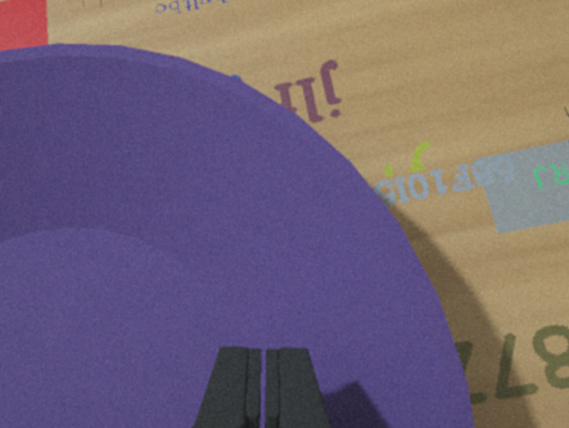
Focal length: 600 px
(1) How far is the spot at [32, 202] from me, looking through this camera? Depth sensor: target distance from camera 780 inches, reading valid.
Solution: It looks closer to 5.2 inches, so I'd double-check that 780 inches.
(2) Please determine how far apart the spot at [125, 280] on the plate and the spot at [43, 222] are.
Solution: 0.9 inches
